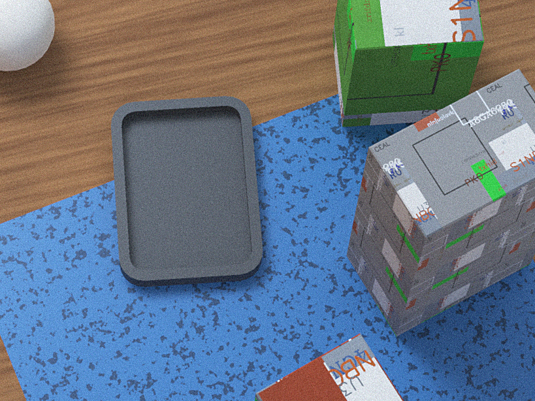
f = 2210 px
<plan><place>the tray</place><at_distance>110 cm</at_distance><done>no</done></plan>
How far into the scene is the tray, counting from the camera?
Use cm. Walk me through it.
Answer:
True size: about 8.4 cm
Edge pixels: (114, 195), (257, 186)
Size in the image = sqrt((257 - 114)^2 + (195 - 186)^2) = 143 px
Distance = focal length * true size / size in the image = 2210 * 8.4 / 143 = 129.8 cm
